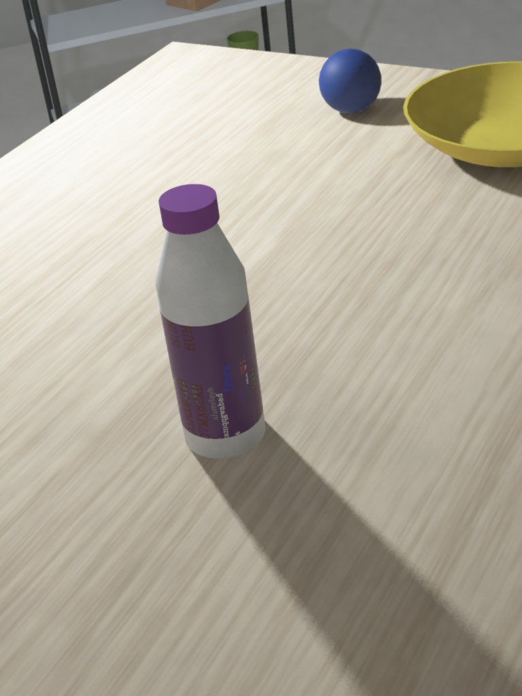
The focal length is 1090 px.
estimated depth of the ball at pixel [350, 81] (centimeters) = 95.4
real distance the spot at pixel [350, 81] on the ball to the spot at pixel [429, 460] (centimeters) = 45.4
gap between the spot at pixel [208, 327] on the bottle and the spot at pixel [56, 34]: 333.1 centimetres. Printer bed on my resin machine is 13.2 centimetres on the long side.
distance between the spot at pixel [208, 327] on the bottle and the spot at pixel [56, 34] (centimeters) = 333.1
